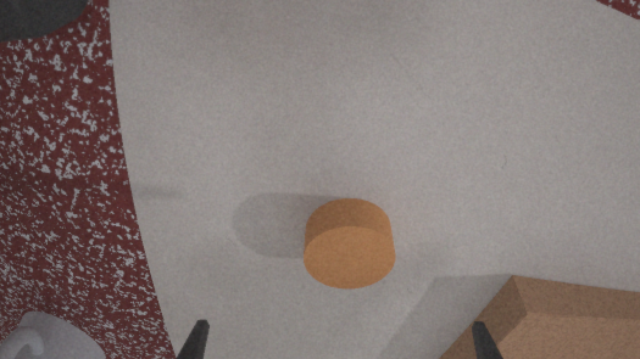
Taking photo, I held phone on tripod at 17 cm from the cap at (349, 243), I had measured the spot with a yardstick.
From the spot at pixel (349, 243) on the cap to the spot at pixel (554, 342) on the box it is 15.6 cm.
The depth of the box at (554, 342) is 20.7 cm.
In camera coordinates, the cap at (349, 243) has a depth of 17 cm.
